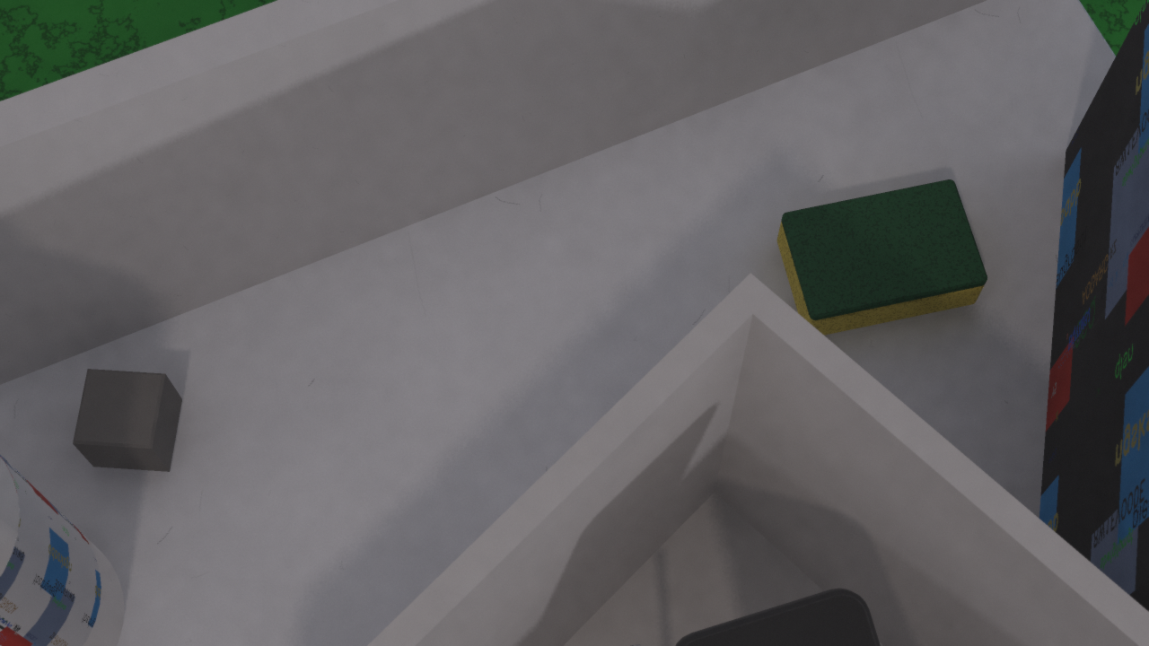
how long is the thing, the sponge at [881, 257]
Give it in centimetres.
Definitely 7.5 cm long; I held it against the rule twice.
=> 7.5 cm
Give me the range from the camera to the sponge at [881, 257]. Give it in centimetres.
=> 66.2 cm
